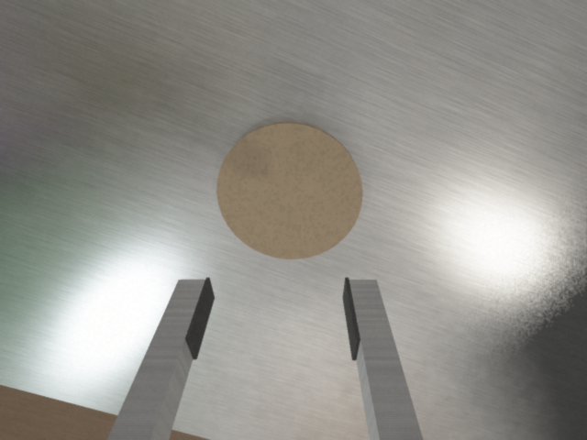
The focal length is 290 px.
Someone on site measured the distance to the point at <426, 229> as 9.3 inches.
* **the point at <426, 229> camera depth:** 9.3 inches.
